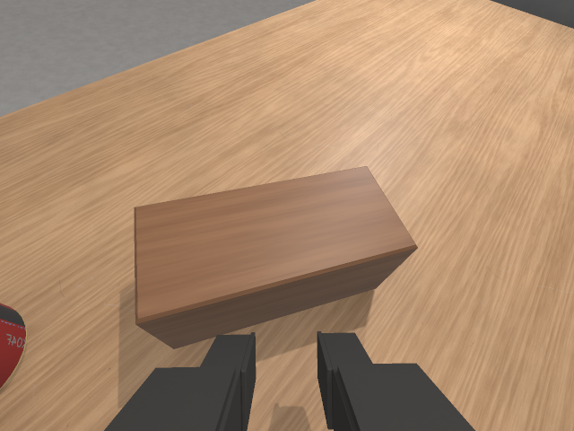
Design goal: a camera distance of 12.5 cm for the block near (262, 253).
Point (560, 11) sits 45.7 cm from the camera.
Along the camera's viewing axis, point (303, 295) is 13.2 cm out.
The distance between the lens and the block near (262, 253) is 11.5 cm.
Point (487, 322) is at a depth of 16.5 cm.
